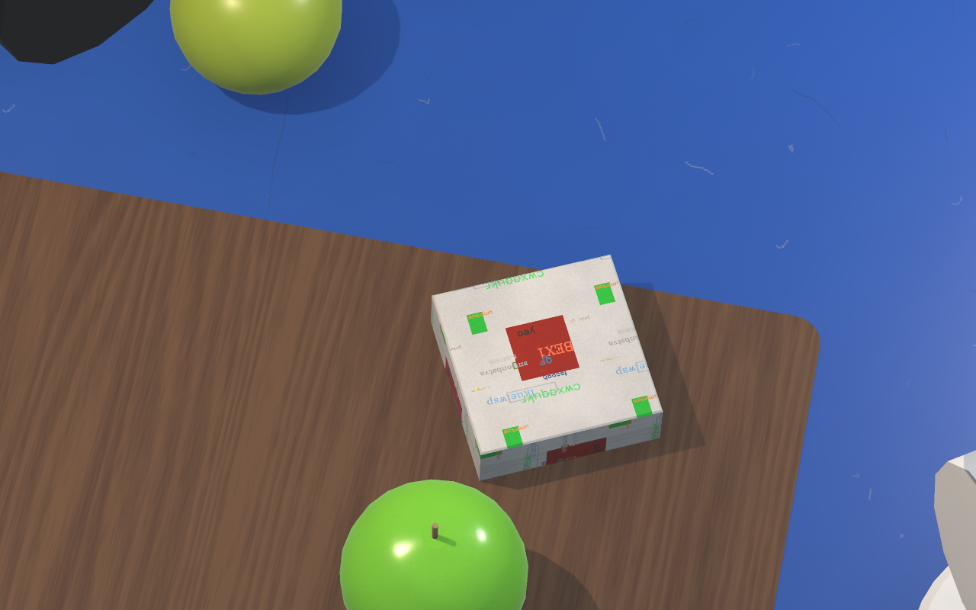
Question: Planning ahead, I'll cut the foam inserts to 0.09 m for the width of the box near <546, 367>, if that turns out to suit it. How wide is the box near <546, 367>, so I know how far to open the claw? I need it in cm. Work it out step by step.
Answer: Depth: about 170.1 cm
Opposite edges: (451, 389), (640, 344)
Span in pixels = sqrt((640 - 451)^2 + (389 - 344)^2) = 194 px
Focal length: about 3930 px
Real span = depth * span in pixels / focal length = 170.1 * 194 / 3930 = 8.4 cm
